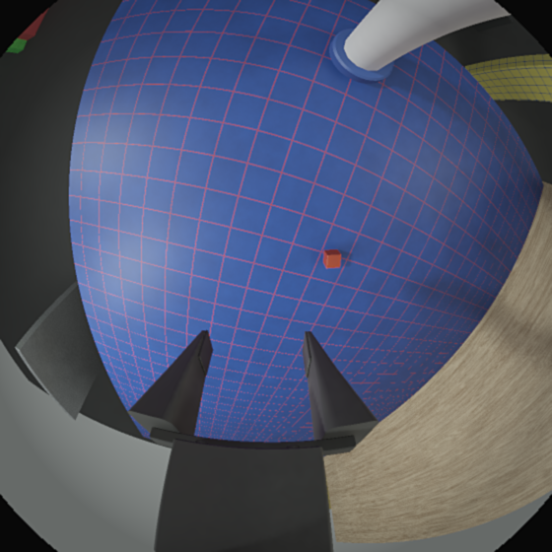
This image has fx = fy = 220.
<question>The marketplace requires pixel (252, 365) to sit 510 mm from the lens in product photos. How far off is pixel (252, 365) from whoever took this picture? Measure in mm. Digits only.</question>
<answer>454</answer>
